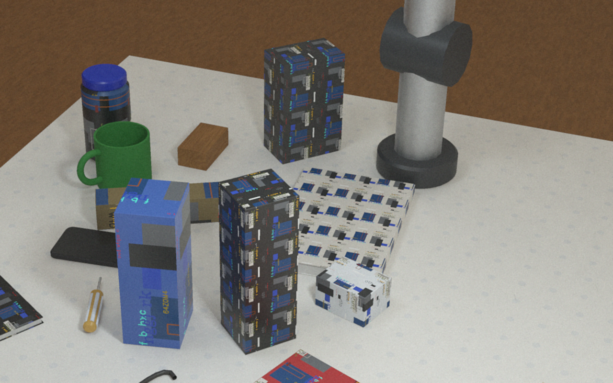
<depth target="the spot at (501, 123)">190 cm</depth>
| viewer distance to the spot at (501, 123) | 190 cm |
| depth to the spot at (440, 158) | 173 cm |
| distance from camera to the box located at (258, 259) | 133 cm |
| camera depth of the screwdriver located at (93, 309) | 143 cm |
